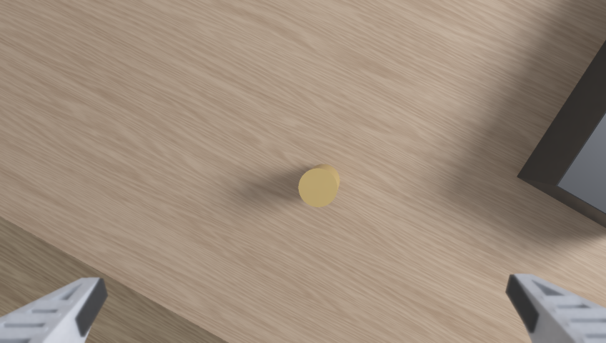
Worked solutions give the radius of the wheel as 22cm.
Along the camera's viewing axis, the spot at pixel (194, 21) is 45.7cm out.
